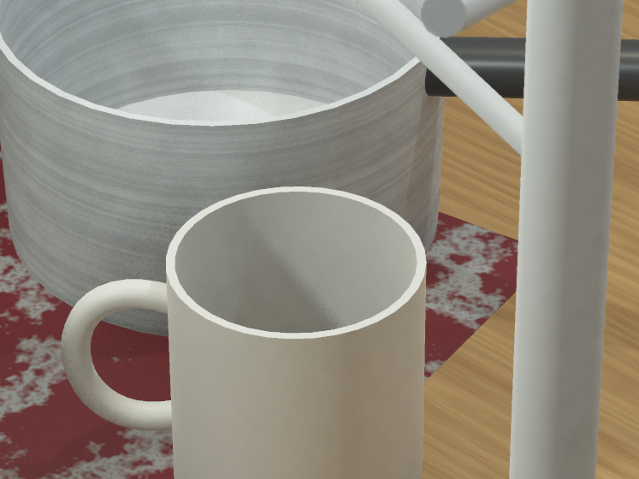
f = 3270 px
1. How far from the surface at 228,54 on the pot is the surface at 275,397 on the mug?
28.1 cm
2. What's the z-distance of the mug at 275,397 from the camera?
105.9 cm
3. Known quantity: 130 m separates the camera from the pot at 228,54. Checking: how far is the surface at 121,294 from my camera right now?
108.6 cm
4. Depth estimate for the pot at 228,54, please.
It looks closer to 131 cm, so I'd double-check that 130 m.
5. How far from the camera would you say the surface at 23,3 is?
123.9 cm
